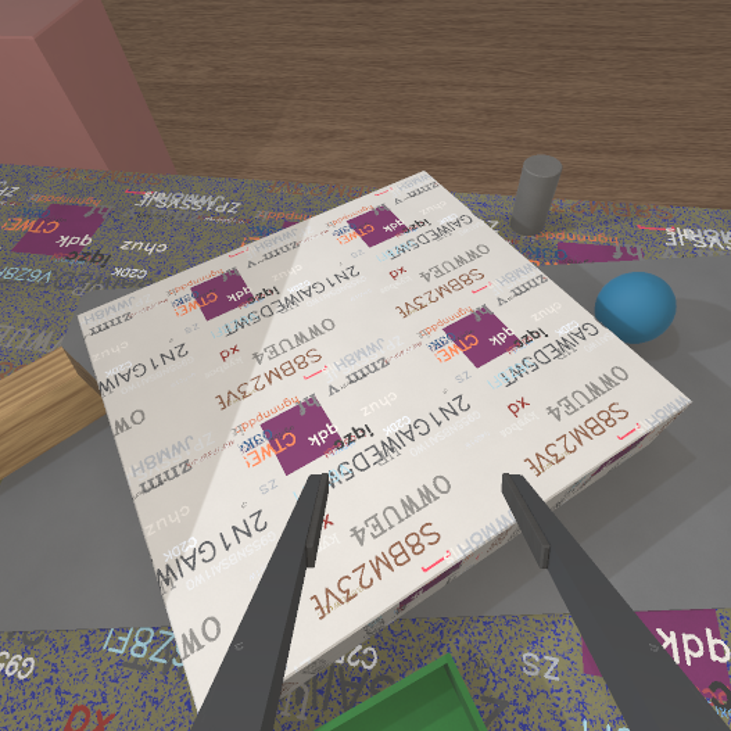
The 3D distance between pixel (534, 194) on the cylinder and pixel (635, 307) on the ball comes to 4.4 in.
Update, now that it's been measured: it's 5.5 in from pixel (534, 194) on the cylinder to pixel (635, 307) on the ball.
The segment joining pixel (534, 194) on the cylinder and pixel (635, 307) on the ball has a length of 5.5 in.
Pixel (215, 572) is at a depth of 9.1 in.
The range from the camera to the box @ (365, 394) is 11.1 in.
